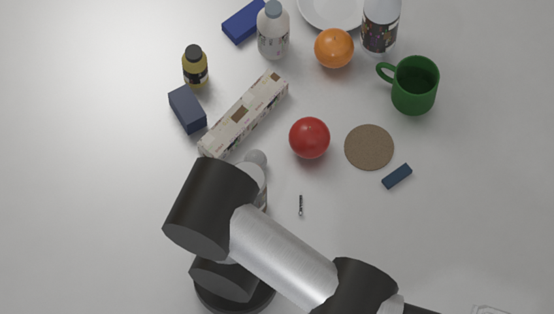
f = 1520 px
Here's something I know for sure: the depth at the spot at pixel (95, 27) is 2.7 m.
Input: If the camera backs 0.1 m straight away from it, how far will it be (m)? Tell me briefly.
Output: That would be 2.8 m.
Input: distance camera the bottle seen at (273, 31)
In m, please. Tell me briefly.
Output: The depth is 2.58 m.
